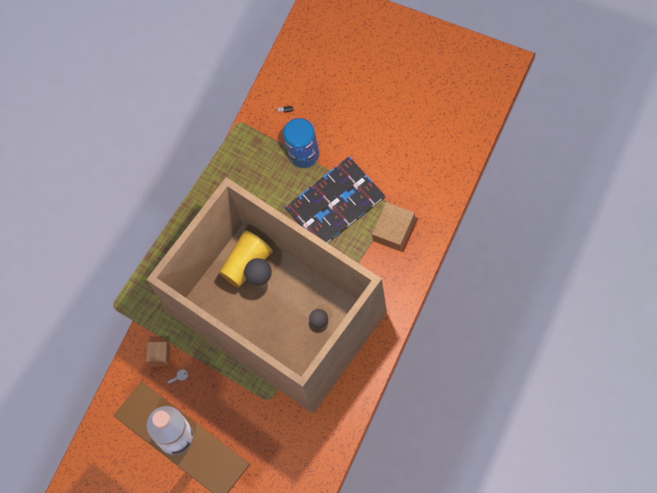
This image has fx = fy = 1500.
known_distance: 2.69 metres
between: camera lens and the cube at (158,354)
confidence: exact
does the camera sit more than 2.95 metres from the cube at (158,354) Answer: No
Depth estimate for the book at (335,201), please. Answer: About 2.79 metres
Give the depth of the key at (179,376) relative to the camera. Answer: About 2.71 metres
